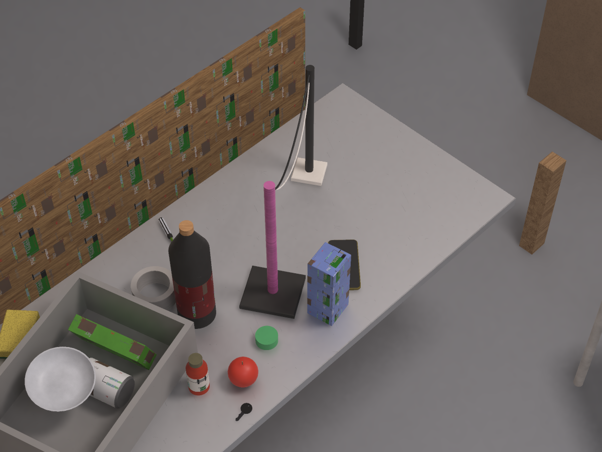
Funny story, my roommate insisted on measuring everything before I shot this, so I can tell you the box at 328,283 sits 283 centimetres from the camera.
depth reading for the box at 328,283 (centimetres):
283
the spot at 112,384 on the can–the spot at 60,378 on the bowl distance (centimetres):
13
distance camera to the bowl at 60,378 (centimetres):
276
